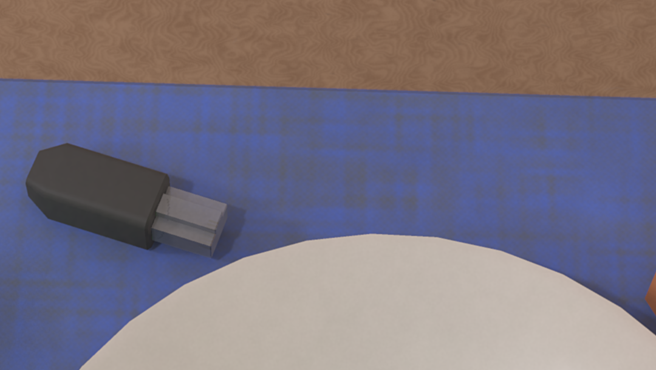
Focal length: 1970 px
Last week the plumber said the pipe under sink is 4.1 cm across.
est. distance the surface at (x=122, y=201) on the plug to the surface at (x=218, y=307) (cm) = 3.7
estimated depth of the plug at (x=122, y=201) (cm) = 45.8
